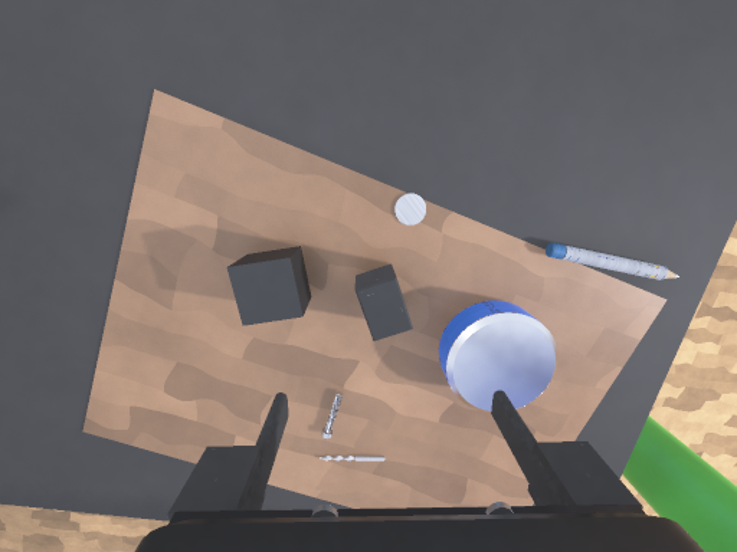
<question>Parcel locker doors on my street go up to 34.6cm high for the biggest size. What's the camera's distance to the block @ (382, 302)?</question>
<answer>approximately 23.1cm</answer>
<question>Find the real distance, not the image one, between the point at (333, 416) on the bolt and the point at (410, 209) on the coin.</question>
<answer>approximately 18.7cm</answer>
